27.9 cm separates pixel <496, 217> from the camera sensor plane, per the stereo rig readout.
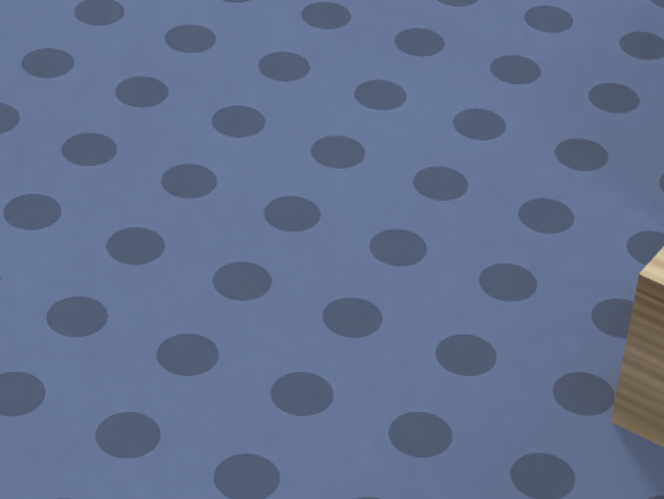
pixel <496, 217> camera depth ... 27.9 cm.
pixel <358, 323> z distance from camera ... 26.1 cm.
